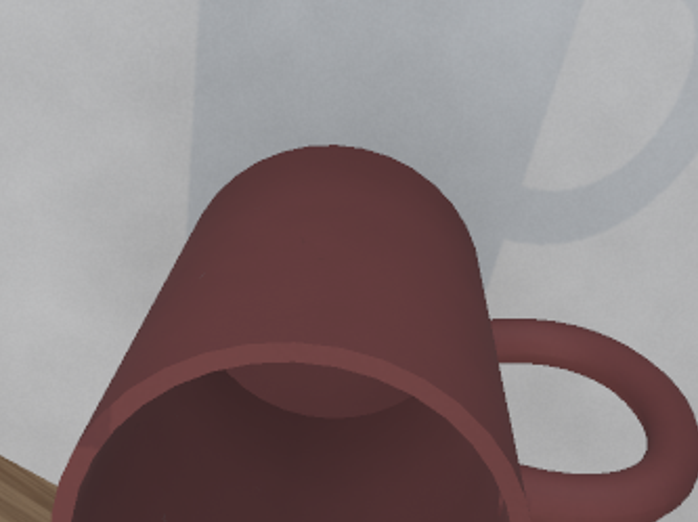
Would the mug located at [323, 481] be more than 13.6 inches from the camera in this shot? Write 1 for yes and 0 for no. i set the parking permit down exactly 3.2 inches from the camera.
0
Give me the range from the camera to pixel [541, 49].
9.3 inches
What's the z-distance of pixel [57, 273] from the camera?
10.3 inches
